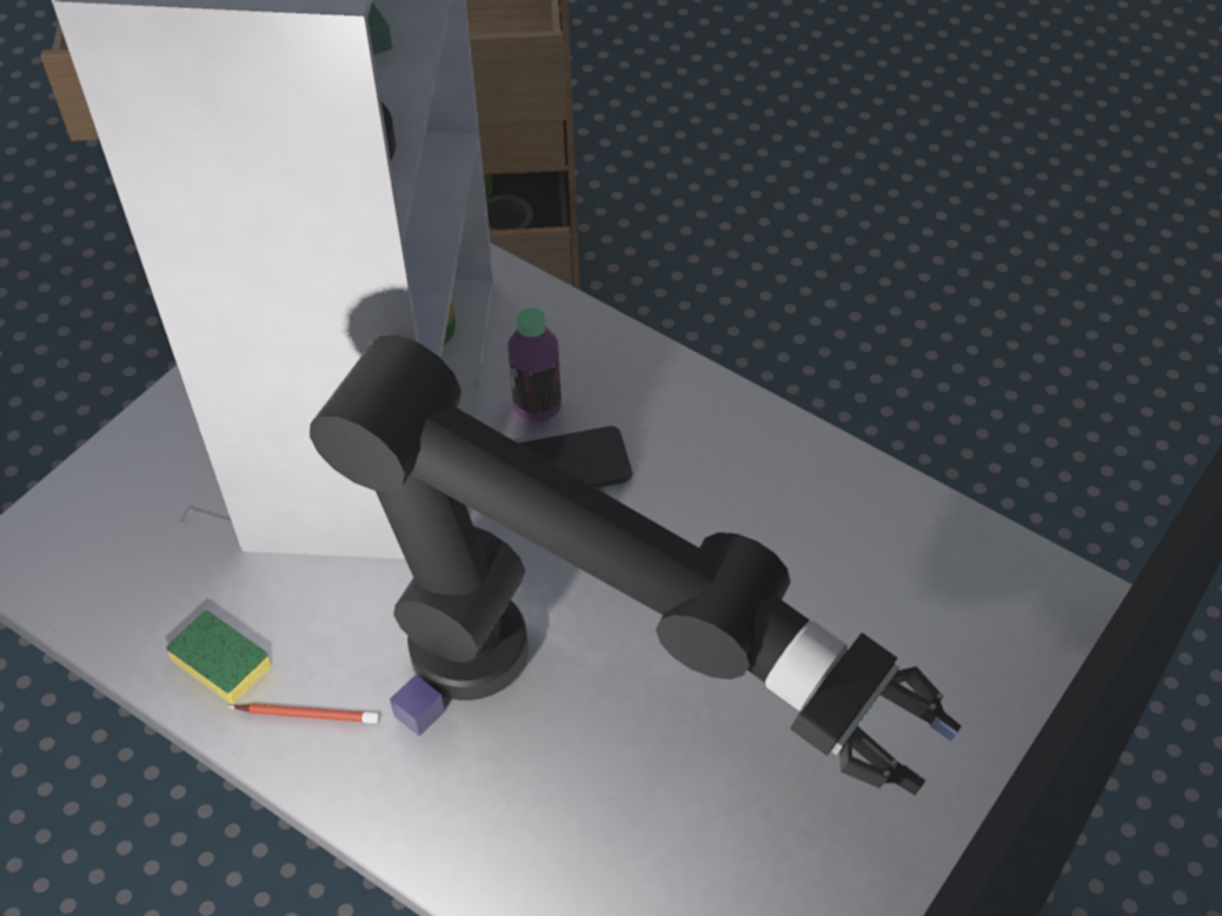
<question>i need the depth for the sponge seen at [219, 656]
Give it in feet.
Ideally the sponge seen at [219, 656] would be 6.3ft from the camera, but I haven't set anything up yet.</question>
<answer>5.3</answer>
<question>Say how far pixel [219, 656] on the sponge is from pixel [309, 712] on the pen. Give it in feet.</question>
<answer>0.3</answer>
